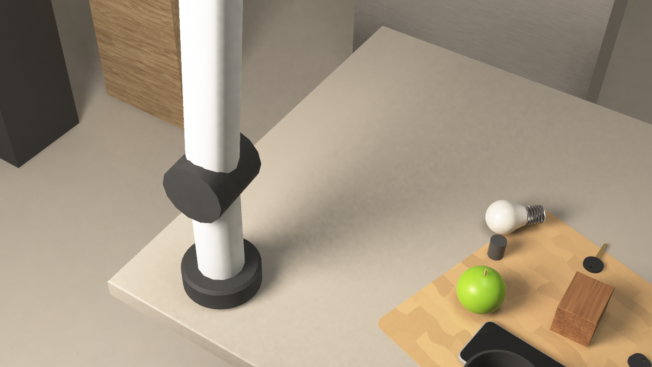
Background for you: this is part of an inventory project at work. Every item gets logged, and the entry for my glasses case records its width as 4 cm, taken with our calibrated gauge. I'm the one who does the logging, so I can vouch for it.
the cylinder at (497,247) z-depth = 110 cm.
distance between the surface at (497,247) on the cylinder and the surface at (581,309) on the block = 14 cm.
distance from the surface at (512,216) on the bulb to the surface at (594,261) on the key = 12 cm.
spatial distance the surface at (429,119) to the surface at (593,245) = 32 cm.
